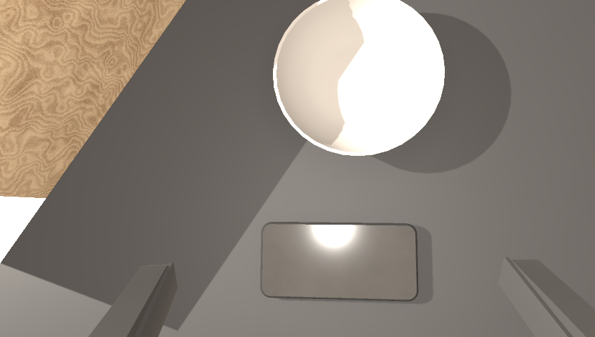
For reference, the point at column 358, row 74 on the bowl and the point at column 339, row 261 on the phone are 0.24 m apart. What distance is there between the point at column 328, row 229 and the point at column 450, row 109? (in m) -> 0.219 m
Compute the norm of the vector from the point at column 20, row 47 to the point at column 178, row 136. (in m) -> 0.459 m
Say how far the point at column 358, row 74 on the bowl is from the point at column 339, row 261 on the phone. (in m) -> 0.24 m
